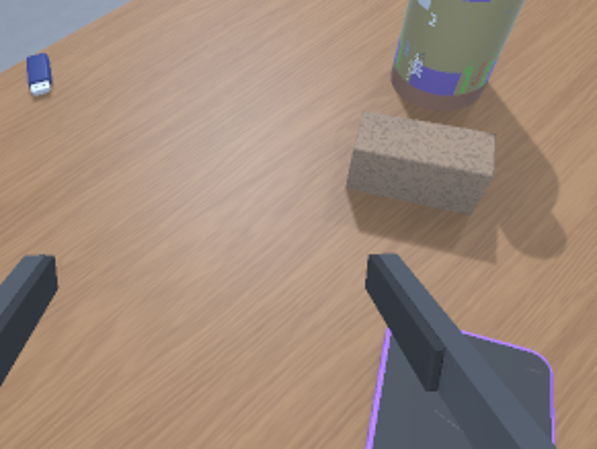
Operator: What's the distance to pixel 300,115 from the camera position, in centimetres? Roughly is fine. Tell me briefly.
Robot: Somewhere near 35 cm.
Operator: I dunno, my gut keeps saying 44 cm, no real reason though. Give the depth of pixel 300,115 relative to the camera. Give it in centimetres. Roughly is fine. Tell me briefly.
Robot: Maybe 35 cm.
